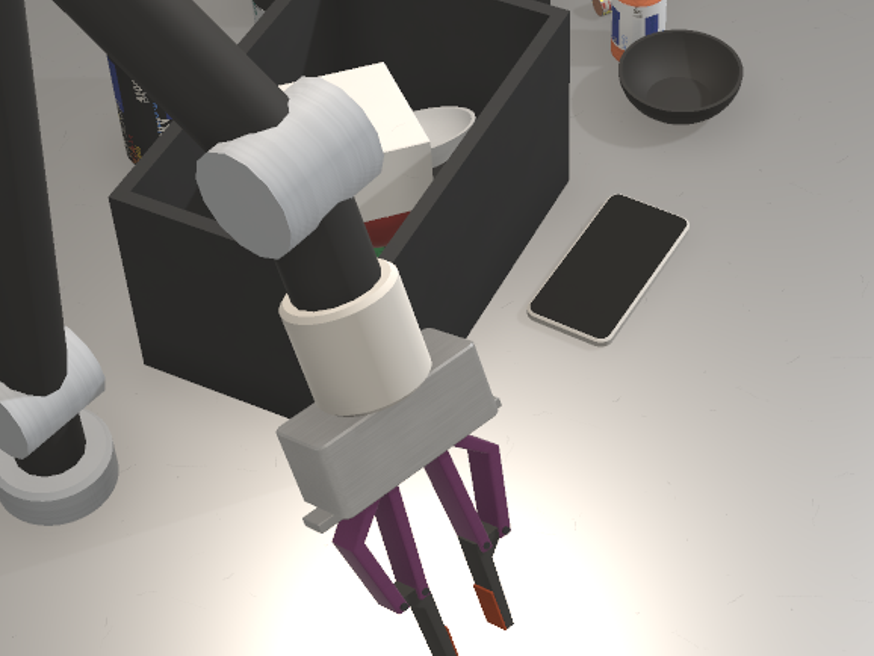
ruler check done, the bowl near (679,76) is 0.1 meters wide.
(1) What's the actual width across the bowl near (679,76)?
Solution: I'll go with the given 0.1 meters.
